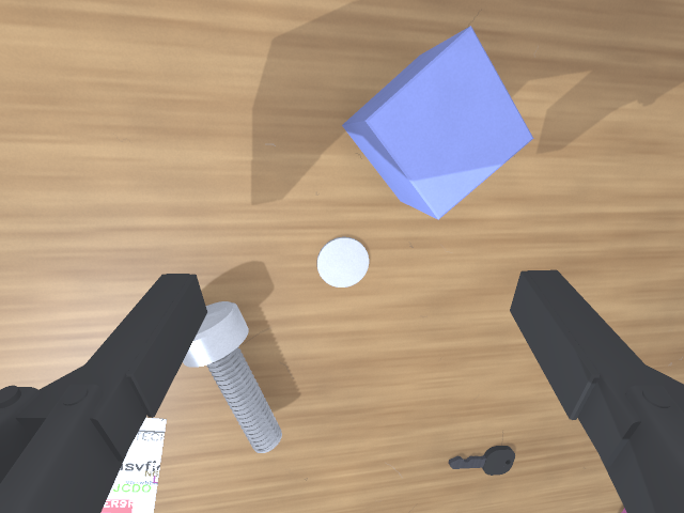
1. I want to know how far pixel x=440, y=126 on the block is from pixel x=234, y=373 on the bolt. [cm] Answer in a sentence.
Measured point to point, pixel x=440, y=126 on the block and pixel x=234, y=373 on the bolt are 13.2 cm apart.
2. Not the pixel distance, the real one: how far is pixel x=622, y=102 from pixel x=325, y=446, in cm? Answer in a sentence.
In the real scene, pixel x=622, y=102 and pixel x=325, y=446 are separated by 24 cm, point to point.
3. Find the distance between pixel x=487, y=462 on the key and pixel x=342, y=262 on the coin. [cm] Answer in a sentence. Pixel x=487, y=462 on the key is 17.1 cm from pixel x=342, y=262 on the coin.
Measured in 3D, the distance from pixel x=487, y=462 on the key to pixel x=342, y=262 on the coin is 17.1 cm.
